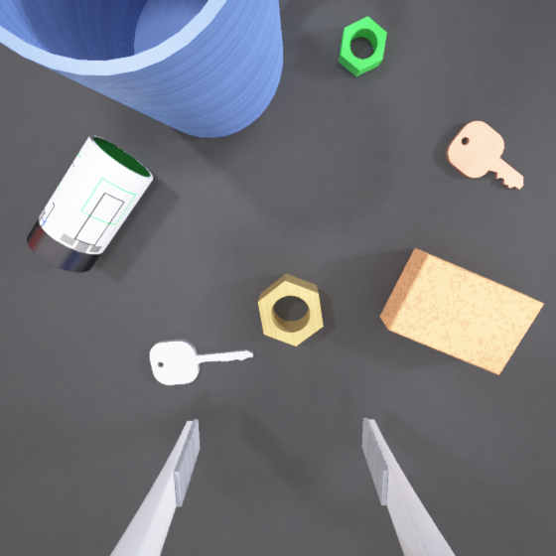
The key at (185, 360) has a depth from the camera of 0.22 m.
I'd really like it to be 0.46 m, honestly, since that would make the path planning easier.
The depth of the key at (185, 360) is 0.22 m.
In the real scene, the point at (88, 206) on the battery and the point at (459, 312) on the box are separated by 0.19 m, point to point.
